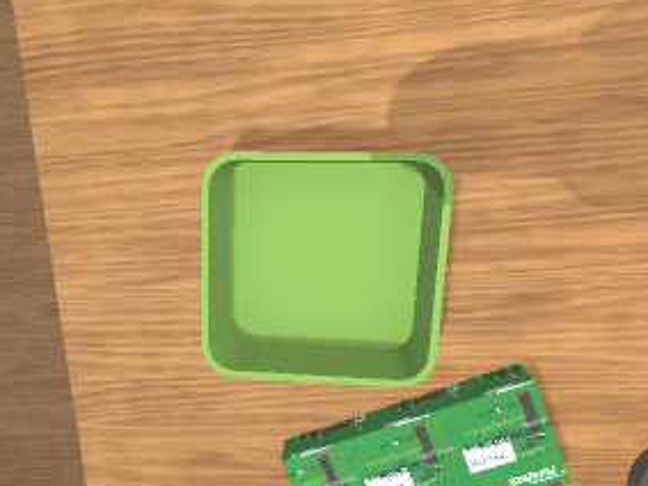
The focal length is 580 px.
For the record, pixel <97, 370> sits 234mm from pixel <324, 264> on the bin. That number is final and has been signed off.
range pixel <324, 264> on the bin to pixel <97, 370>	234mm
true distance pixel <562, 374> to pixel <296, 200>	266mm
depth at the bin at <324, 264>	500mm
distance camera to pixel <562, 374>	514mm
